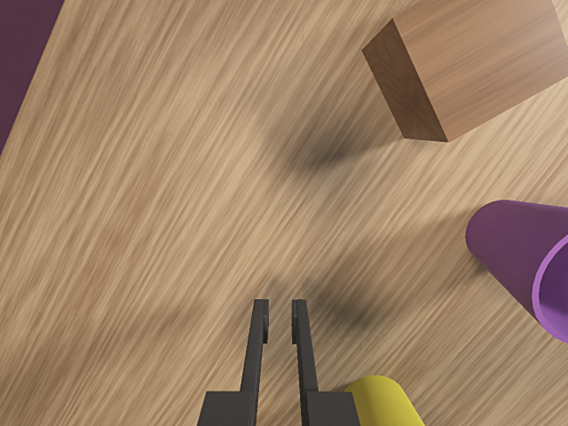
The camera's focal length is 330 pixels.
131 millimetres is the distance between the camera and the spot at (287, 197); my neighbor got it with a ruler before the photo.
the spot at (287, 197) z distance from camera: 131 millimetres
